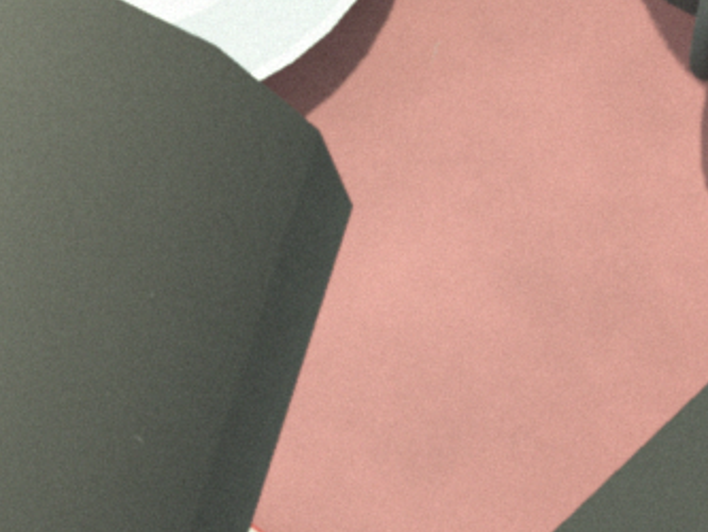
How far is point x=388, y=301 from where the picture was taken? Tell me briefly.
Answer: Seen from the camera, point x=388, y=301 lies at a depth of 125.2 centimetres.
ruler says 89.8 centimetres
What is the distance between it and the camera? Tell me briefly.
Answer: The range from the camera to point x=388, y=301 is 89.8 centimetres.
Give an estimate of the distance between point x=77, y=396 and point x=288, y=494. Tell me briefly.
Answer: Taking depth into account, point x=77, y=396 and point x=288, y=494 are 47.7 centimetres apart.
